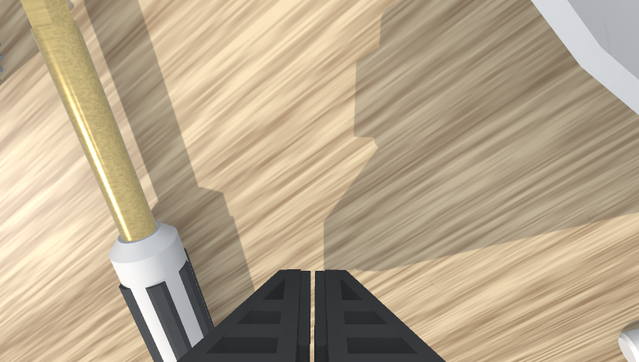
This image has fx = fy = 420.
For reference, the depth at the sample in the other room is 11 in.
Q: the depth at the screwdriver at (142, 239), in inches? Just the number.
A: 3.7
